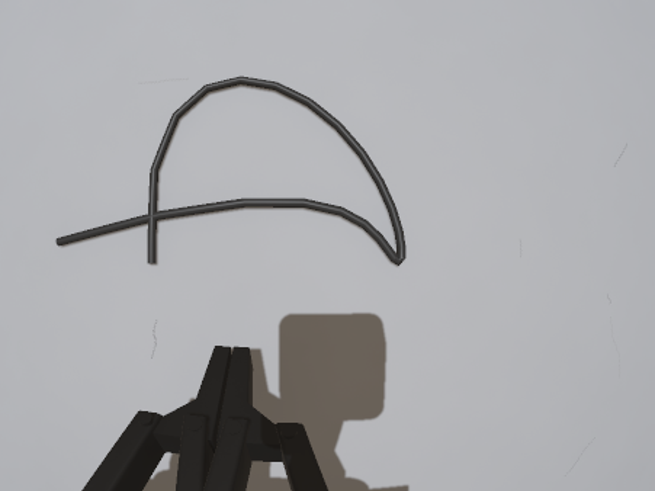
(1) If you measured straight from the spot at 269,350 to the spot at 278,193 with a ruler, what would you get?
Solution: 6.2 cm
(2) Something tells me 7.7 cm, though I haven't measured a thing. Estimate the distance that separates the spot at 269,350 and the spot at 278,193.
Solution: 6.2 cm
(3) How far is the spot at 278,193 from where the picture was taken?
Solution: 15 cm
